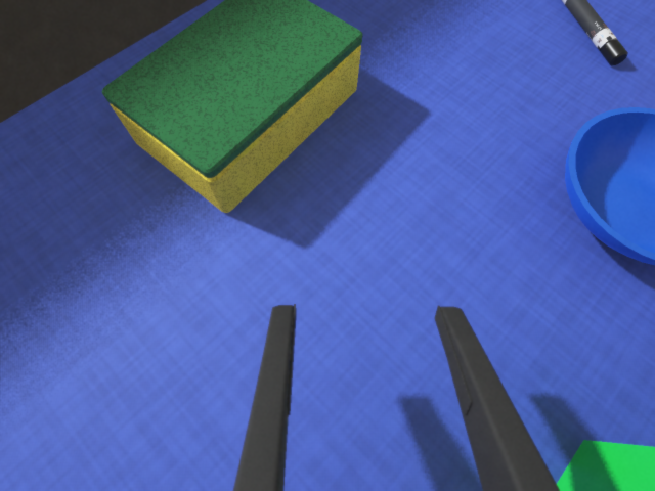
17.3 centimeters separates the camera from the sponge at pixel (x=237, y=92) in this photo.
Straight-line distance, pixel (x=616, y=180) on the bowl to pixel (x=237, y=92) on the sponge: 18.9 centimeters.
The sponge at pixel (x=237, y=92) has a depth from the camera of 17.3 centimeters.
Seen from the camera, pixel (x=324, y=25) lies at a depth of 19.1 centimeters.
